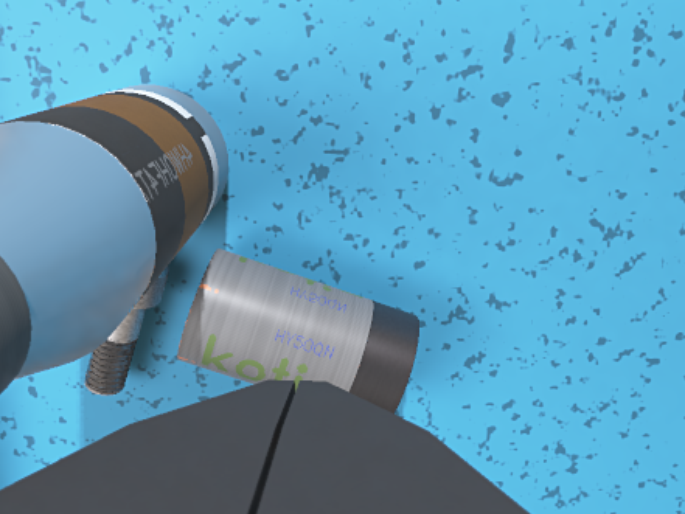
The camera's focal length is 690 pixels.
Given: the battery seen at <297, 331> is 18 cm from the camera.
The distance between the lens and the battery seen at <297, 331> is 18 cm.
